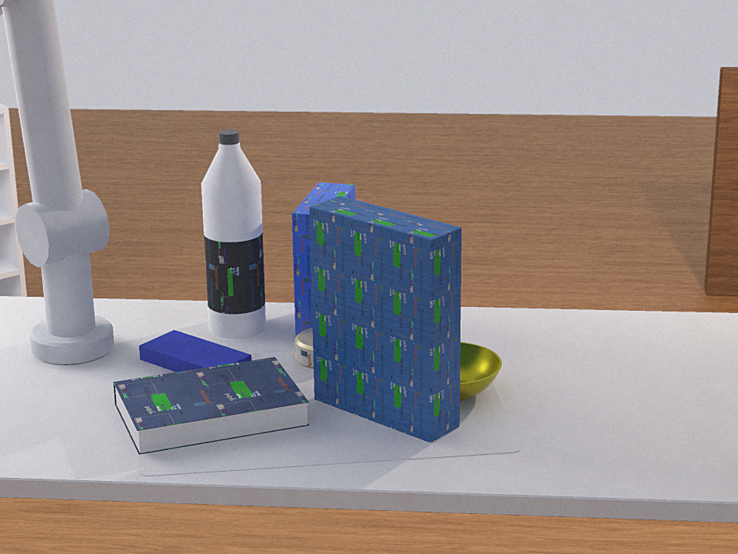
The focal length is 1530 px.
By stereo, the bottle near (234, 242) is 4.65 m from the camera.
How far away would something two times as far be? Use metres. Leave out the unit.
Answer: 9.3
